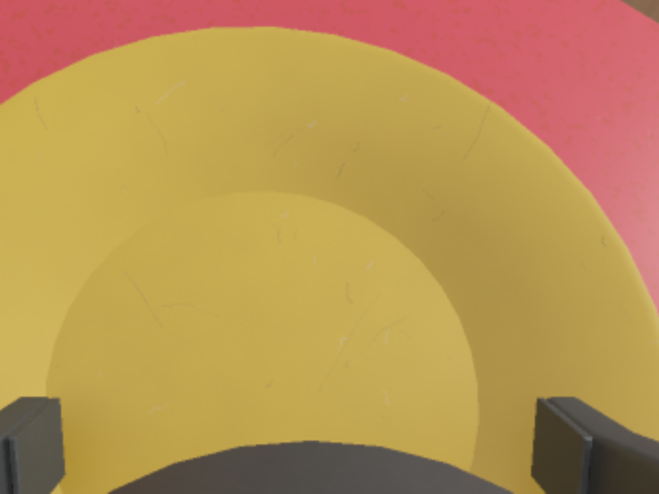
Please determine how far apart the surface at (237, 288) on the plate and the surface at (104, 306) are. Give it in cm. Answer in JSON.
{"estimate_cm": 3.3}
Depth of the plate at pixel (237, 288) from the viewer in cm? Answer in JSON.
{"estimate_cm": 15}
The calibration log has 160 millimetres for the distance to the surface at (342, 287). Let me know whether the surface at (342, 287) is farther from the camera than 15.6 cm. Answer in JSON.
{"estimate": true}
